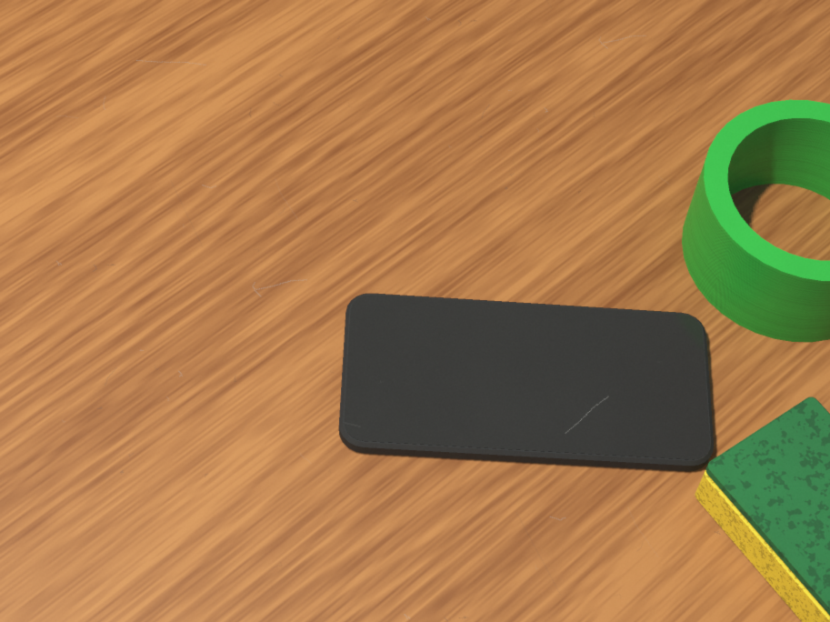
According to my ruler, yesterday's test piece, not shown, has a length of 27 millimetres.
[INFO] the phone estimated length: 155 millimetres.
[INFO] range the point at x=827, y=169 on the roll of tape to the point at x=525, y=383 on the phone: 180 millimetres.
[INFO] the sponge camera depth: 687 millimetres.
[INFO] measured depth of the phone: 733 millimetres.
